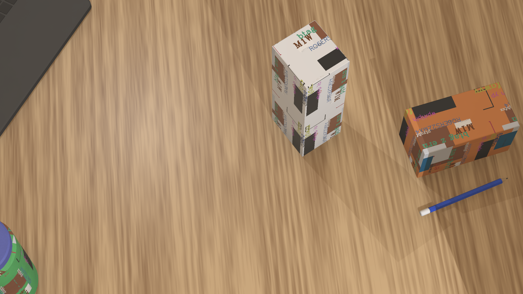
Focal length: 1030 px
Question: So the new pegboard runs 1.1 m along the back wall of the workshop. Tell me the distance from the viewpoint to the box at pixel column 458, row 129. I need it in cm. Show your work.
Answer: True size ≈ 15.0 cm
Endpoints: (404, 145), (513, 112)
Apparent size = √((513 − 404)² + (145 − 112)²) = 114 px
Distance from the camera = focal length × true size / apparent size = 1030 × 15.0 / 114 = 135.5 cm
